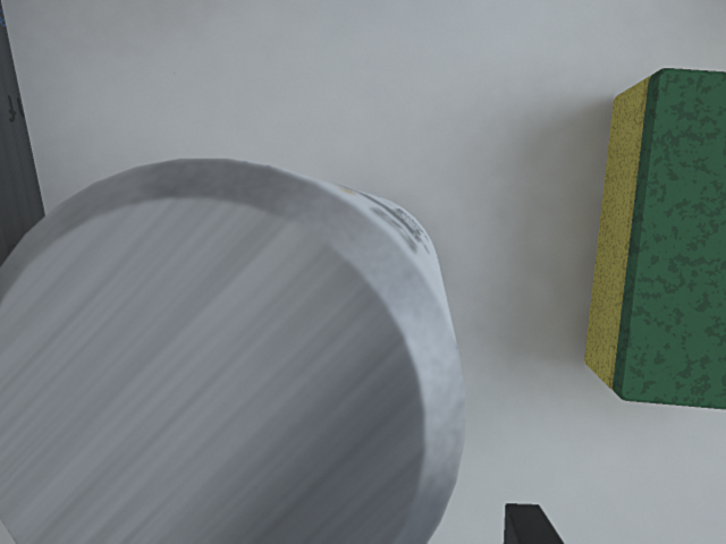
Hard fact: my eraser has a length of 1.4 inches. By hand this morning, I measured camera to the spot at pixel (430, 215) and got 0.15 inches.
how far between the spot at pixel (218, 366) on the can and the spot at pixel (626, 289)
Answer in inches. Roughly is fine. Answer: I'd say 5 inches.
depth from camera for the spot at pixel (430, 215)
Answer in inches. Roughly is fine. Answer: Roughly 7 inches. The 0.15 inches figure must have the wrong number or unit.
